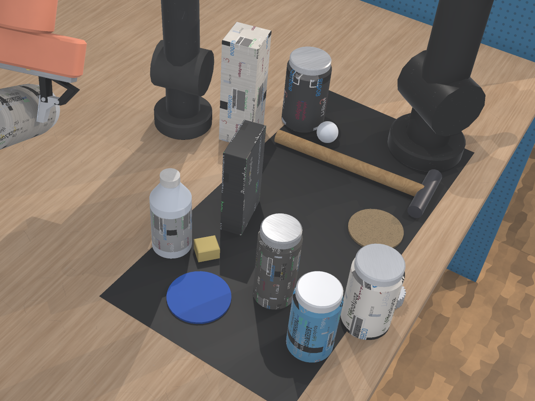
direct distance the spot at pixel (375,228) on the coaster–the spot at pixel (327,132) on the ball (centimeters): 22.9
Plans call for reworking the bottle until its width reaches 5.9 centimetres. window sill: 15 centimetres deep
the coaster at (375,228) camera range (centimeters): 123.4
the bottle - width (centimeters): 6.2
